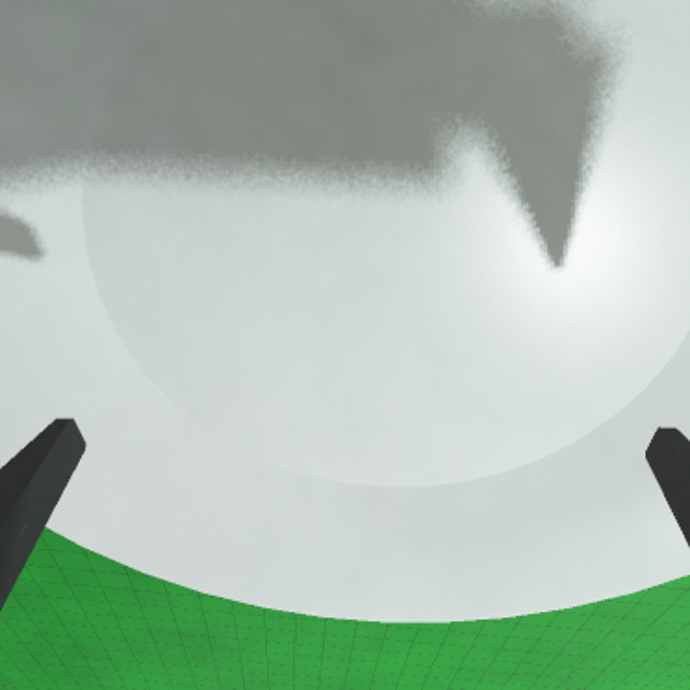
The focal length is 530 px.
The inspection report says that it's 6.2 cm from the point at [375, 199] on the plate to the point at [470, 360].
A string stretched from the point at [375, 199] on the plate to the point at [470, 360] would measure 6.2 cm.
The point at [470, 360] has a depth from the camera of 17 cm.
